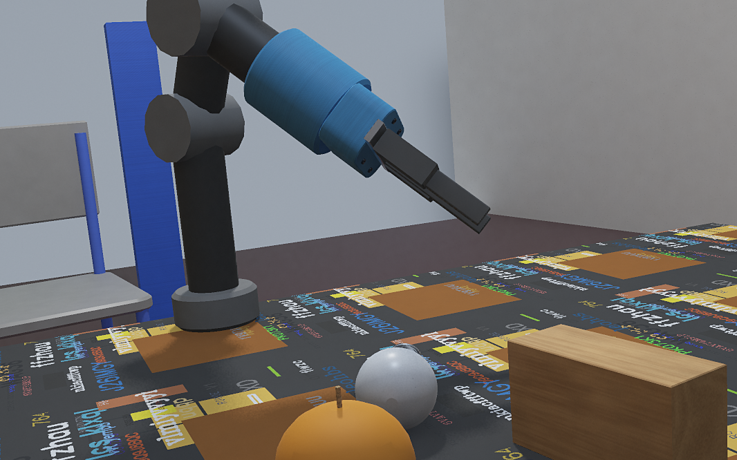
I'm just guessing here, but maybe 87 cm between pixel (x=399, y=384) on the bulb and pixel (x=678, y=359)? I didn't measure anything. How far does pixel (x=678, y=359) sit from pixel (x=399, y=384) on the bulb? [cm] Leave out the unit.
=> 16.2
